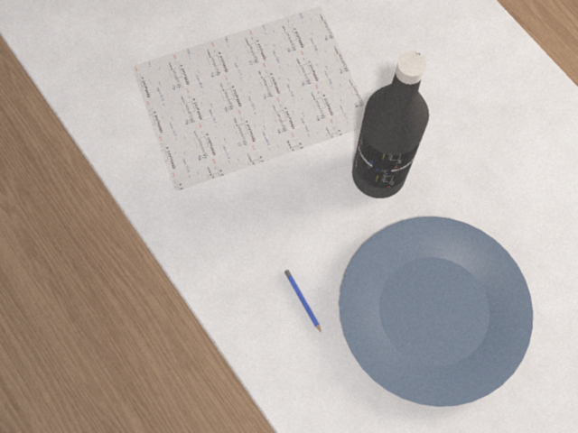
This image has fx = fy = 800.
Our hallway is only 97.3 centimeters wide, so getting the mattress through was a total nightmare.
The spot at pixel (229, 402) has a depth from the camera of 170.9 centimeters.
